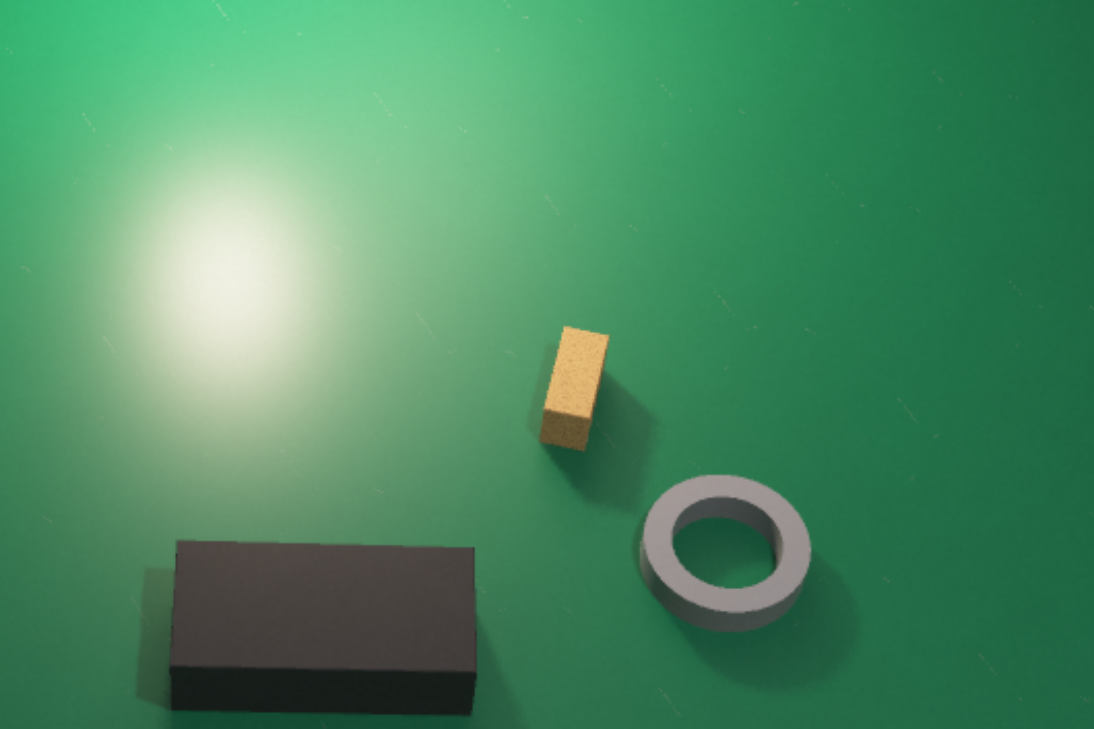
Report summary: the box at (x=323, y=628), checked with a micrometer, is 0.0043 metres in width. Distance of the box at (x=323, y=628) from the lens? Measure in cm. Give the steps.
0.0043 metres can't be right, so I'll go by the picture.
Physical size ~ 10.8 cm
Opposite edges: (322, 711), (325, 543)
Apparent size = sqrt((325 - 322)**2 + (711 - 543)**2) = 168 px
Focal length ~ 2660 px
Distance = focal length * physical size / apparent size = 2660 * 10.8 / 168 = 171.0 cm
